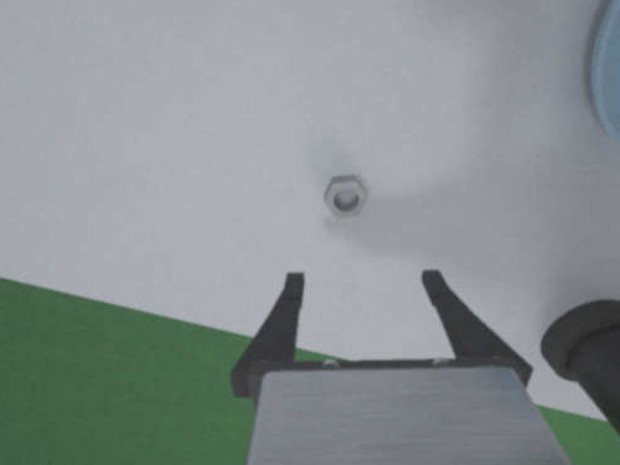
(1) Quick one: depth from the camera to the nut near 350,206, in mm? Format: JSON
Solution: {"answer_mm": 216}
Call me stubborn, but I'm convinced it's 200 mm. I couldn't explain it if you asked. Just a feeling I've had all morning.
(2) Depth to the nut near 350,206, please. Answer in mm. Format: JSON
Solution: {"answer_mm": 216}
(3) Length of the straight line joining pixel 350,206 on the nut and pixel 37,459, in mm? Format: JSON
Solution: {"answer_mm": 2161}
